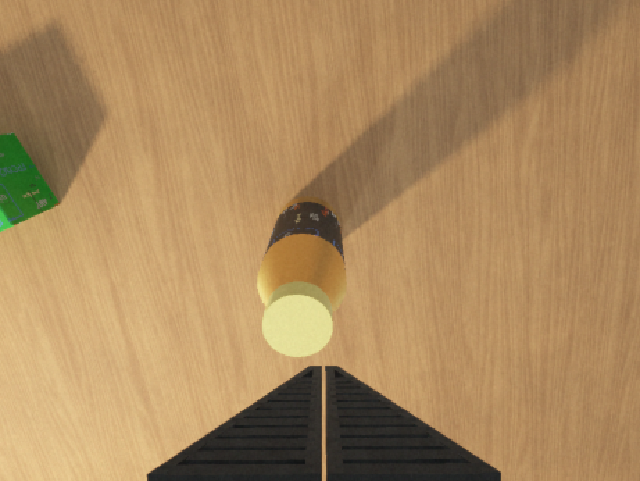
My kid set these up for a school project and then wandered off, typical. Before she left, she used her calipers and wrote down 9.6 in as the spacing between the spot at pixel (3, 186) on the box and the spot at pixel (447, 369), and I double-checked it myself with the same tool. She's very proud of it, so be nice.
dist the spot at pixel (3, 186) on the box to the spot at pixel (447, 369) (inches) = 9.6
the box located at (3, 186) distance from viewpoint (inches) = 7.7
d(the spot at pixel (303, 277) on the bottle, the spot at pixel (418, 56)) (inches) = 4.8
